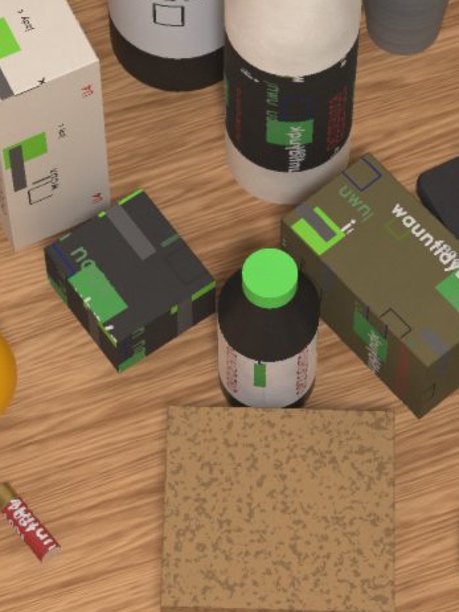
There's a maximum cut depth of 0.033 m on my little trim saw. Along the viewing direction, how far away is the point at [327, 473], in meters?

Approximately 1.5 m.

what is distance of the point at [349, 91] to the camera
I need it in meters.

1.6 m from the camera.

